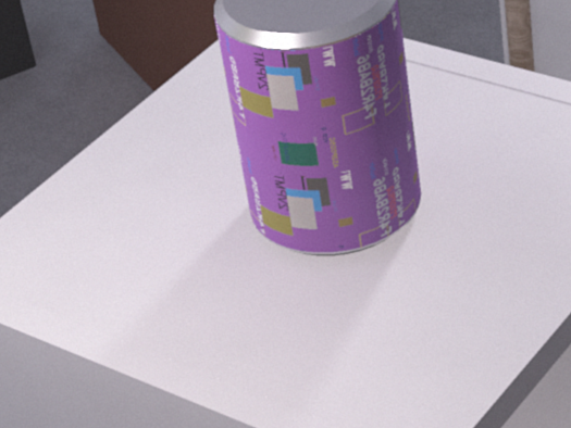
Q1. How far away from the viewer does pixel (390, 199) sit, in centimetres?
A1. 80.7

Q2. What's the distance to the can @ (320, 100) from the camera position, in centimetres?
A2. 76.6

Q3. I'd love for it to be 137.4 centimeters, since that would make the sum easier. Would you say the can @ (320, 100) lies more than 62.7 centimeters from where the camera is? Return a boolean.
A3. true

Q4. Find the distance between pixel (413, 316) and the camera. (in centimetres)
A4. 78

